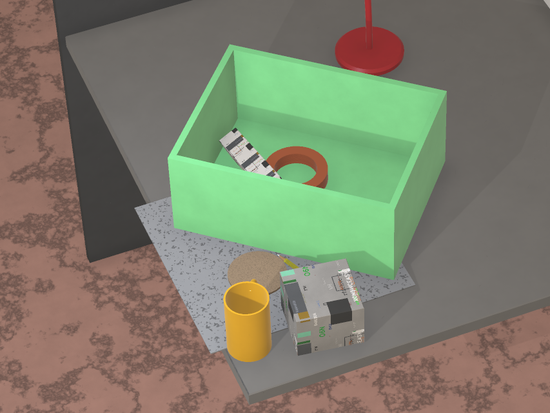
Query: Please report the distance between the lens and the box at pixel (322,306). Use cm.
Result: 386 centimetres
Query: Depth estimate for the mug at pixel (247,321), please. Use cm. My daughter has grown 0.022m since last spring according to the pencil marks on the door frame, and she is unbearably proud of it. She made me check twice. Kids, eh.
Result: 382 centimetres
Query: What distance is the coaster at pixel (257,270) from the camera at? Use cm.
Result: 403 centimetres
